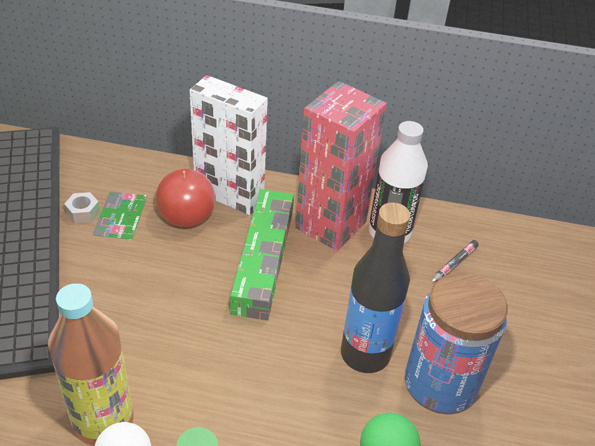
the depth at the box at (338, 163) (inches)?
35.9in
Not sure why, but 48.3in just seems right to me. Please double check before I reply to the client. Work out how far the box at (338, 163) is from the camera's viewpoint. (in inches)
35.9in
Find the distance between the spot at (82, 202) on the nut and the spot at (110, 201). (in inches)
1.5in
